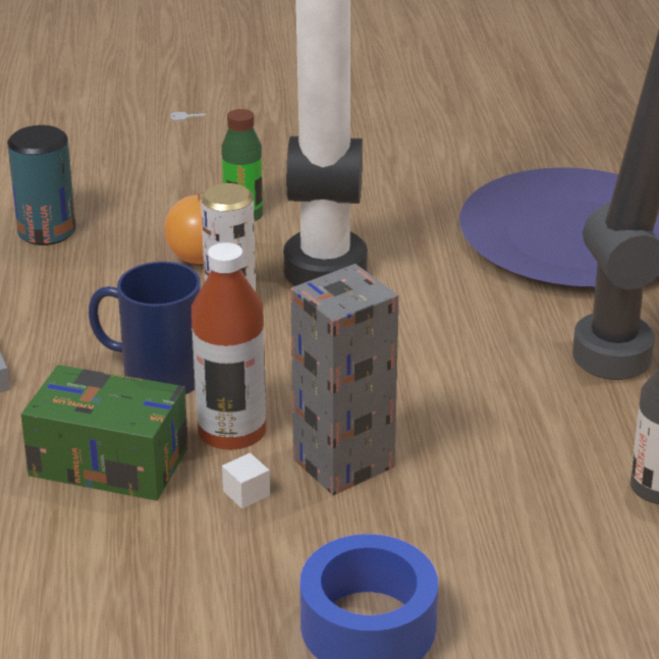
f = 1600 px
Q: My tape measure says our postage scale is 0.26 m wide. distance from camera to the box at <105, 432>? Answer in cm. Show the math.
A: Physical span ≈ 10.2 cm
Opposite edges: (93, 488), (114, 375)
Apparent span = √((114 − 93)² + (488 − 375)²) = 115 px
Depth = focal length × physical span ÷ apparent span = 1600 × 10.2 ÷ 115 = 141.9 cm
